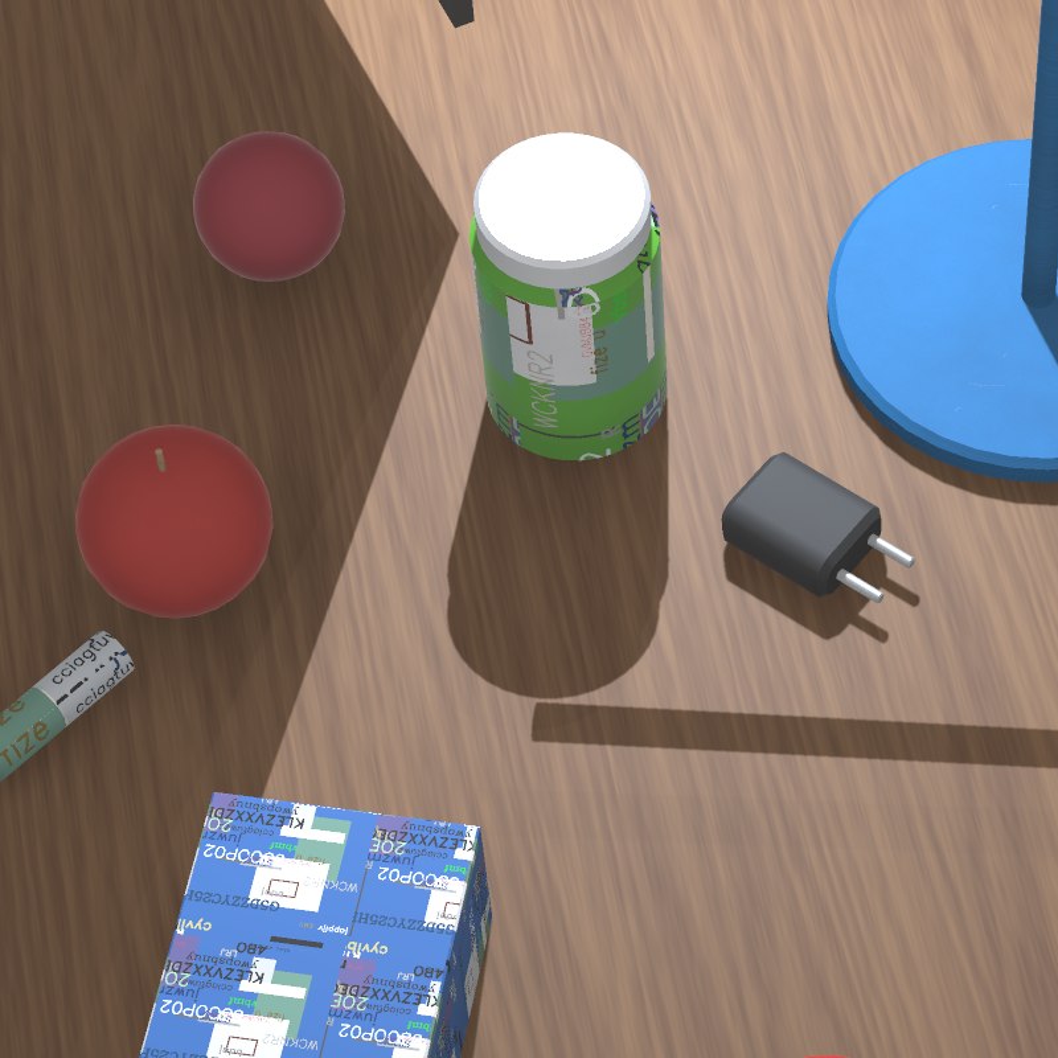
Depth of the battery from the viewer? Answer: 139 centimetres.
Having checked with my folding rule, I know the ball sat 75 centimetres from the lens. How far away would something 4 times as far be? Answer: 300 centimetres.
